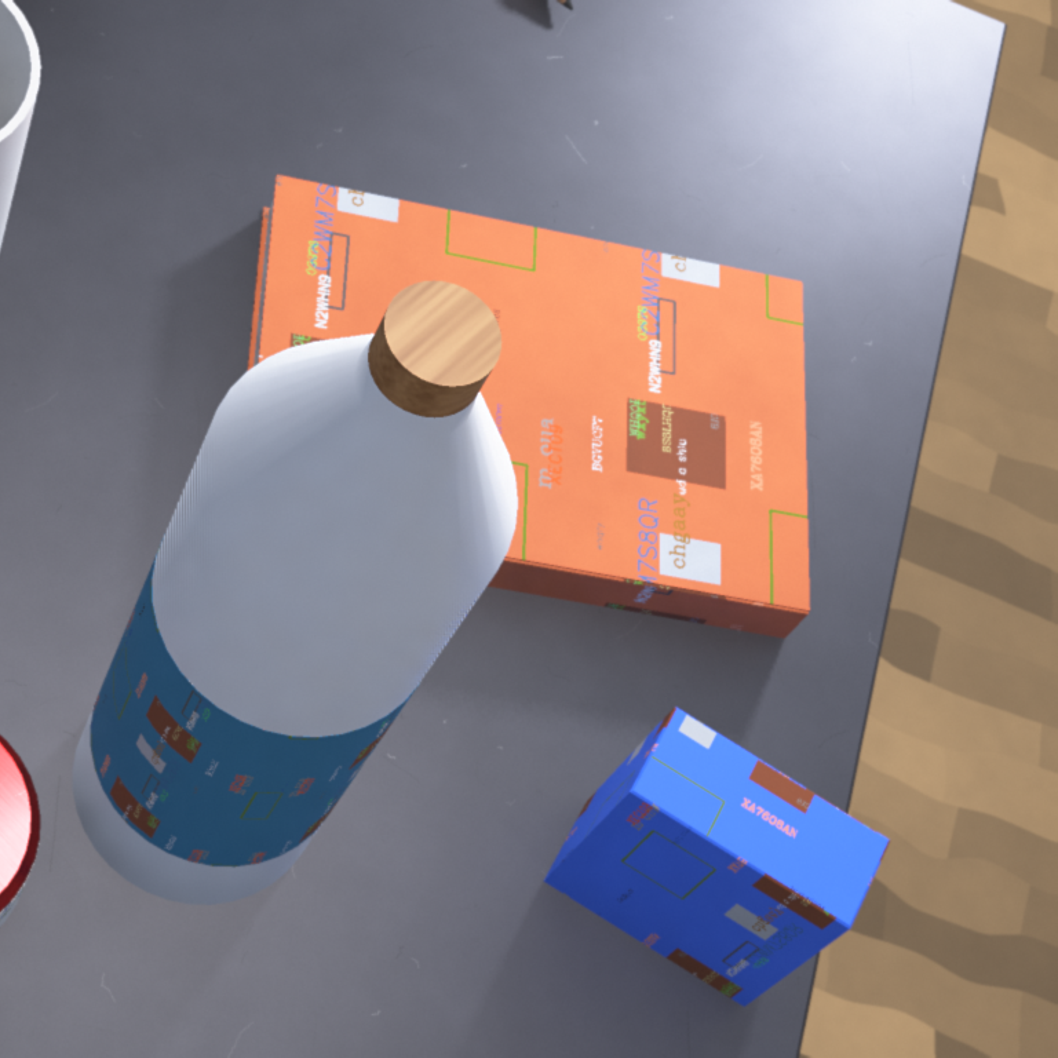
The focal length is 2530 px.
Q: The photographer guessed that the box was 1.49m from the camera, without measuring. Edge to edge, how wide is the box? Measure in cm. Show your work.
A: Depth ≈ 85.6 cm
Opposite edges: (599, 788), (838, 936)
Size in the image = √((838 - 599)² + (936 - 788)²) = 281 px
Physical size = depth · size in the image / focal length = 85.6 · 281 / 2530 = 9.5 cm
